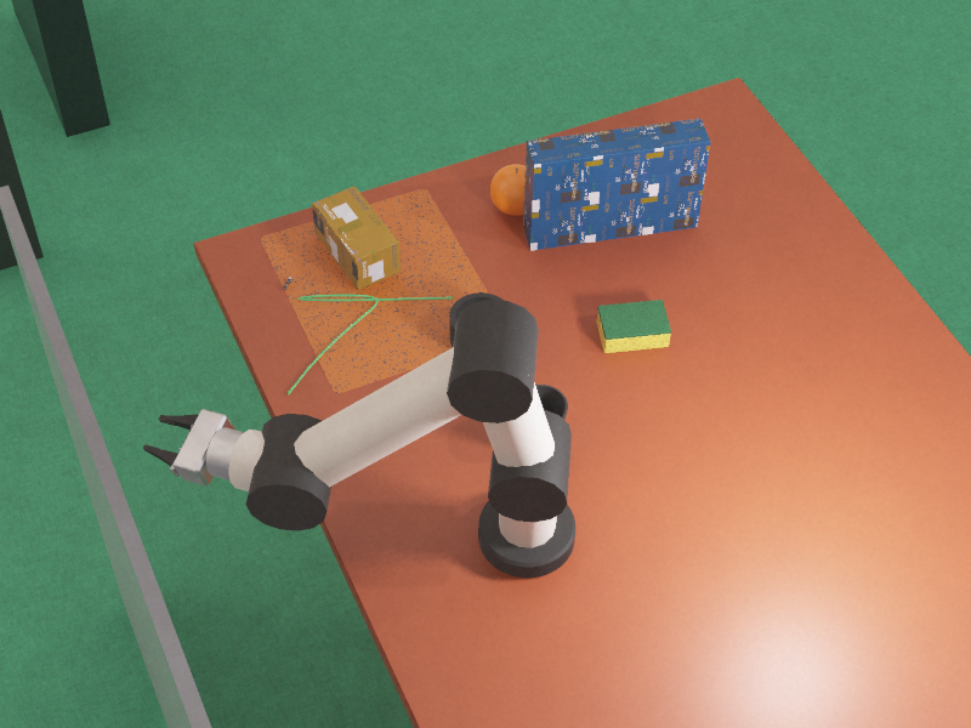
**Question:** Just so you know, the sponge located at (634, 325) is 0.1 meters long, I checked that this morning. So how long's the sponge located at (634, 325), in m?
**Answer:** 0.1 meters

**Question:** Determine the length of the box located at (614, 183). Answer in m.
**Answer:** approximately 0.3 meters

